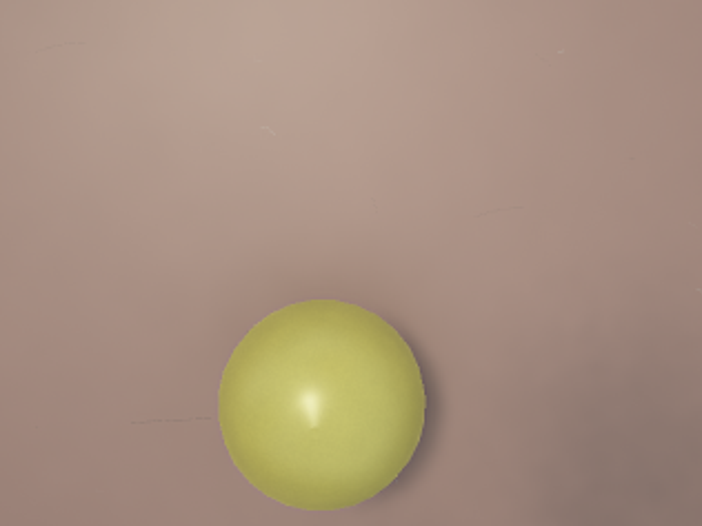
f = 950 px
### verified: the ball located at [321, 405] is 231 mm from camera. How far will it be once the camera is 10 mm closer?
221 mm

